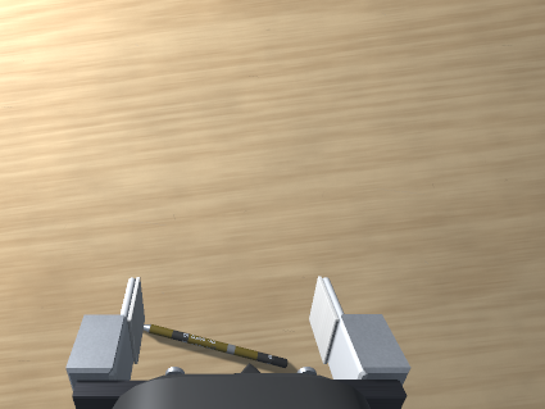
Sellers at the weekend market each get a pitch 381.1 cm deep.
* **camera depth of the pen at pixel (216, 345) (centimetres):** 32.1
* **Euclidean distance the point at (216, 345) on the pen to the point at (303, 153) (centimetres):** 19.1
